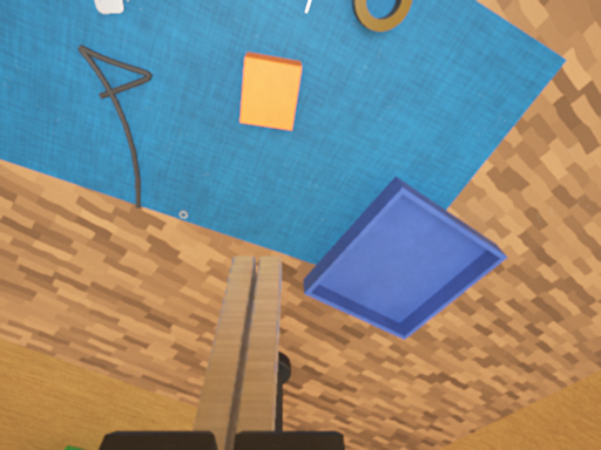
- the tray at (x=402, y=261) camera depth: 497 millimeters
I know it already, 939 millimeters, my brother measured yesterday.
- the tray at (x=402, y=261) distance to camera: 939 millimeters
